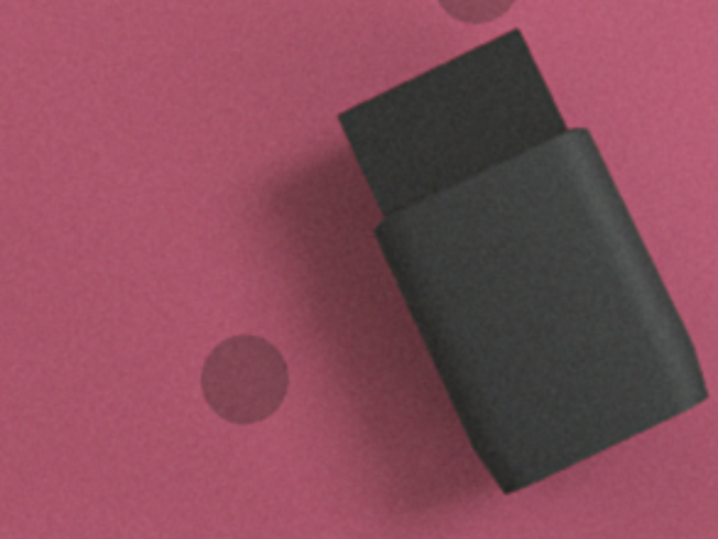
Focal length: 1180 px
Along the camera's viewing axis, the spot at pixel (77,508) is 6.1 inches out.
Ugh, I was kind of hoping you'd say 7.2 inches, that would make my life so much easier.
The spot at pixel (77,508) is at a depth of 6.1 inches.
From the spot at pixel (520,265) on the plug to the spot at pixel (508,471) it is 0.9 inches.
